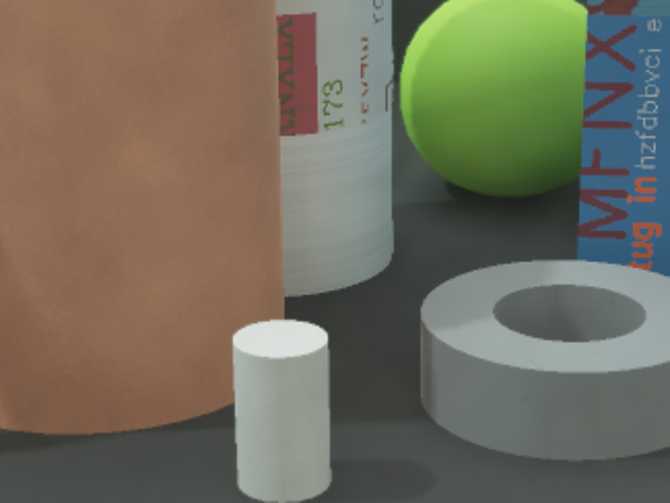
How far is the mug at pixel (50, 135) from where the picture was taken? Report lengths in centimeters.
about 36.3 cm
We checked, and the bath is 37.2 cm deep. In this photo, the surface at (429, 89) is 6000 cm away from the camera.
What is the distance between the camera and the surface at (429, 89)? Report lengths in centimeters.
6000 cm can't be right. It looks like about 50.1 cm.
